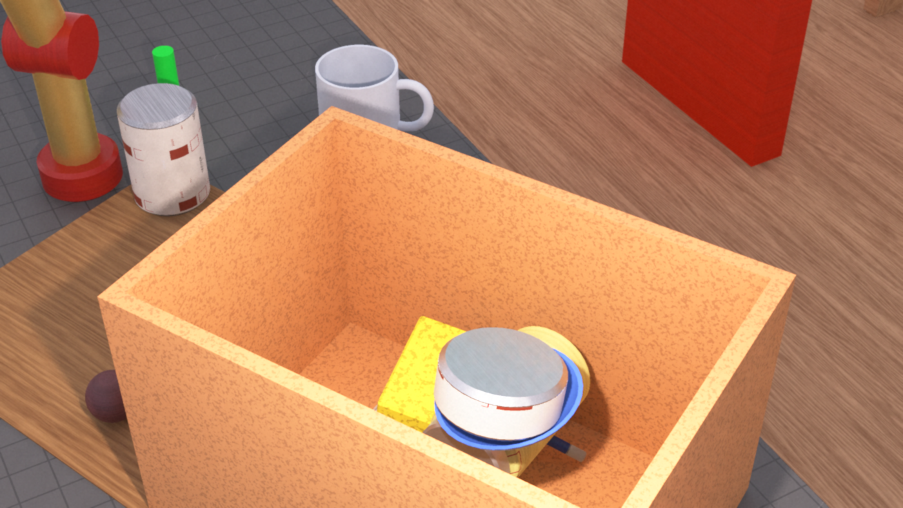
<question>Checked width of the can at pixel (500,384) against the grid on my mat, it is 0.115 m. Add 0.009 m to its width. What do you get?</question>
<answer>0.124 m.</answer>
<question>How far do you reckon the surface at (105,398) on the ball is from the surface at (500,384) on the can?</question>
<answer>About 0.521 m.</answer>
